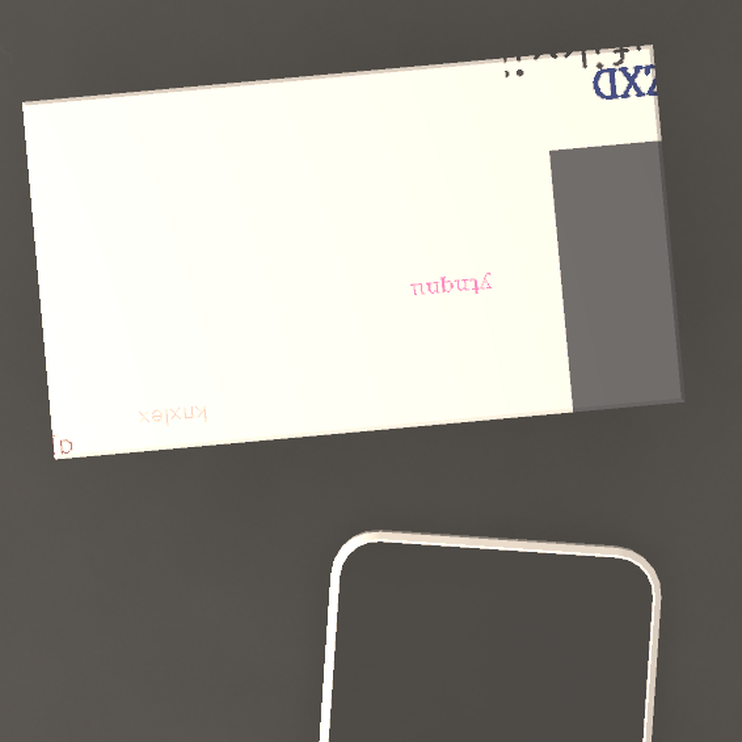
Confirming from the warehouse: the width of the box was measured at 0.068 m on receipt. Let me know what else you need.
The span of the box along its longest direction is 0.119 m.
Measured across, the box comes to 0.068 m.
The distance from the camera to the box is 0.447 m.
